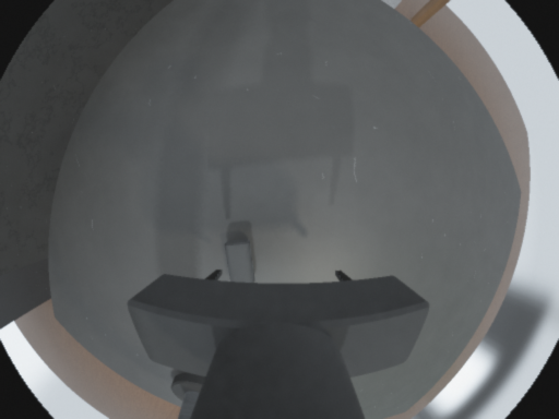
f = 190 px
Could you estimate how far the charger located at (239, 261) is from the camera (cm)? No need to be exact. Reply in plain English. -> The scene depth at the charger located at (239, 261) is 17 cm.
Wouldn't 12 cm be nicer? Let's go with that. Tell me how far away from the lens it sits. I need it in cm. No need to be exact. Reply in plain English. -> The charger located at (239, 261) sits 17 cm from the camera.
